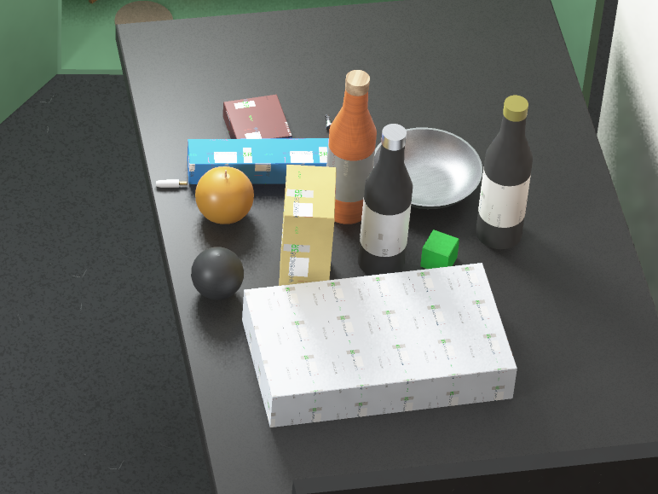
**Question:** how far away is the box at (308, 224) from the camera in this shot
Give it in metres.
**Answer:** 4.33 m

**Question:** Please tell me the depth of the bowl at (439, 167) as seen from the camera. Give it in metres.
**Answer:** 4.62 m

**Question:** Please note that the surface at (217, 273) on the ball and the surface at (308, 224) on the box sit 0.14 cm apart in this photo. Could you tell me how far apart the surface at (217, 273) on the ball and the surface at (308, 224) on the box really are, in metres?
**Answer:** 0.14 cm can't be right. It looks like about 0.14 m.

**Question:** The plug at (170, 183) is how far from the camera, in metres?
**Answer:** 4.57 m

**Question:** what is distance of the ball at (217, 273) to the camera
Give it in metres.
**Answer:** 4.39 m

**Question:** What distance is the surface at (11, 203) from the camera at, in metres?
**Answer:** 5.42 m

